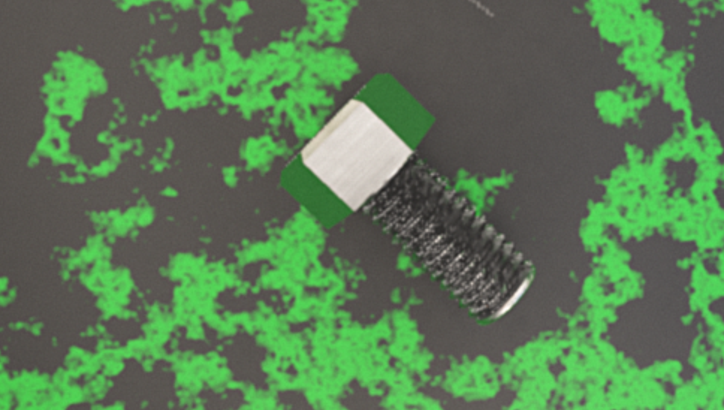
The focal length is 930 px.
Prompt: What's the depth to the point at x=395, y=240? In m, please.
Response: 0.217 m

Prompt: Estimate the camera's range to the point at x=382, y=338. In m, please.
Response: 0.238 m

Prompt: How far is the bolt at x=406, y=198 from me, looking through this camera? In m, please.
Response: 0.211 m

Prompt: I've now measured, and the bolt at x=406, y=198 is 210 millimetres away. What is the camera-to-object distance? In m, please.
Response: 0.21 m

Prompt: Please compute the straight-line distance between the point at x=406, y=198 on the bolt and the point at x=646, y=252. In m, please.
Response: 0.069 m

